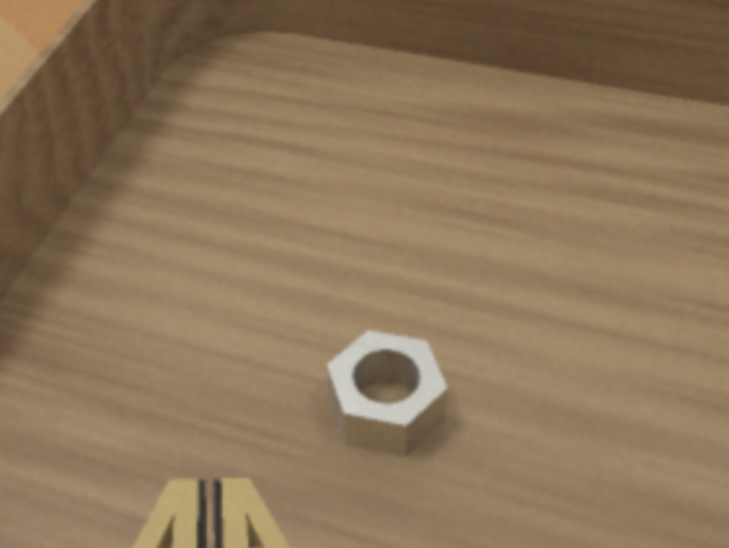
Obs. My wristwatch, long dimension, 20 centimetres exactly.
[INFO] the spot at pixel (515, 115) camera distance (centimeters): 29
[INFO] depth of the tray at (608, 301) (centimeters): 25
